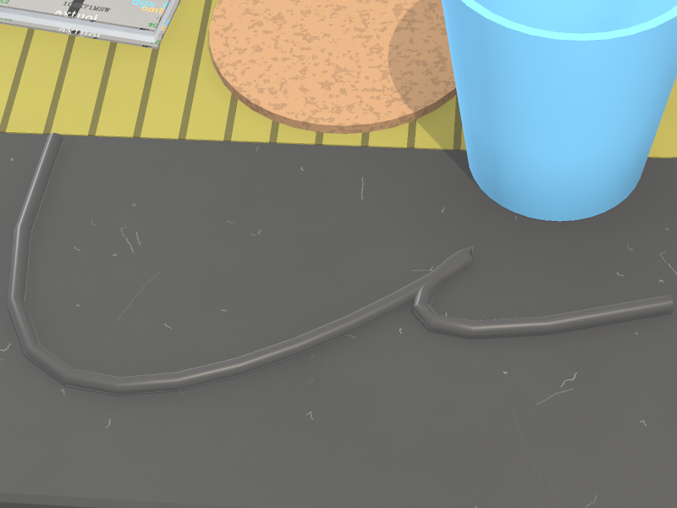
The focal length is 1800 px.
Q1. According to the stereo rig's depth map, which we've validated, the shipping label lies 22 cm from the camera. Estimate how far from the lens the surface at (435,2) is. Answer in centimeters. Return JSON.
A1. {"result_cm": 66.7}

